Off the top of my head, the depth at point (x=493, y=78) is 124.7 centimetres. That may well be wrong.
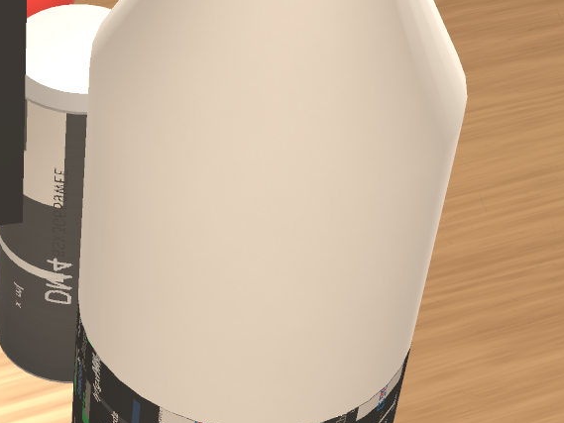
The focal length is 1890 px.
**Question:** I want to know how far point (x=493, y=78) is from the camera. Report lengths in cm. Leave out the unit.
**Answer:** 179.5

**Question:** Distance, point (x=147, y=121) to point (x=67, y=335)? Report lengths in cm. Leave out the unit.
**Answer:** 24.6

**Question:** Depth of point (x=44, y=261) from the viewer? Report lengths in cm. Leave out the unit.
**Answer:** 62.4

